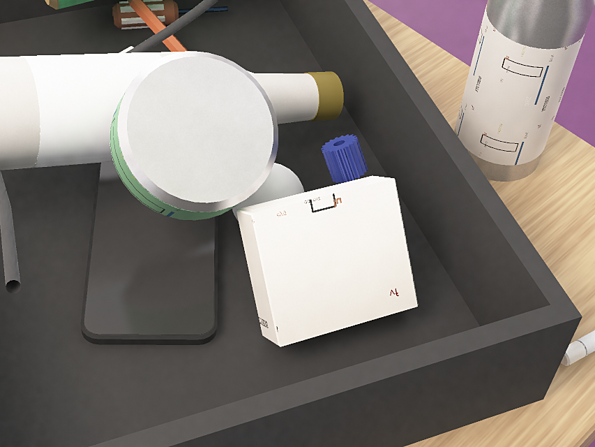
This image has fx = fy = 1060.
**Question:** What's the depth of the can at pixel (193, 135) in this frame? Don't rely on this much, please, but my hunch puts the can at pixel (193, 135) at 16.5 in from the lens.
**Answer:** 21.3 in

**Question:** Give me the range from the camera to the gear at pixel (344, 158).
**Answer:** 22.8 in

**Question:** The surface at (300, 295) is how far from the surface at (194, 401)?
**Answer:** 3 in

